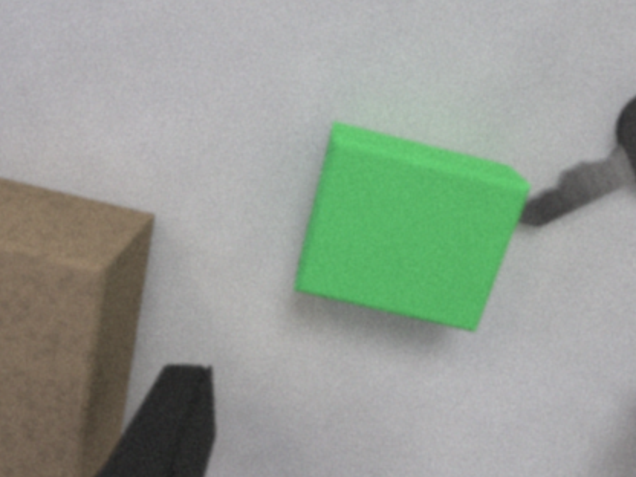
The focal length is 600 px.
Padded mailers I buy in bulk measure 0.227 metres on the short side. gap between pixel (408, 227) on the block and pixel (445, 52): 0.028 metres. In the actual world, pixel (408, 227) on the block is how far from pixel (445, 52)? 0.028 metres, going by the figure you gave.
